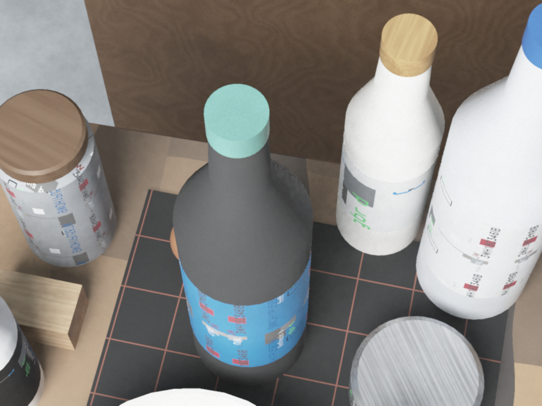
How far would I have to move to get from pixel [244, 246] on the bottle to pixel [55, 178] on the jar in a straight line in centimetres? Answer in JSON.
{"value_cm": 16}
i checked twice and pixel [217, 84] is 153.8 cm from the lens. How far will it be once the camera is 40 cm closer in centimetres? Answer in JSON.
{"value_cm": 113.8}
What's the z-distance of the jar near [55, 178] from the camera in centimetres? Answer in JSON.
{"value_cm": 78.1}
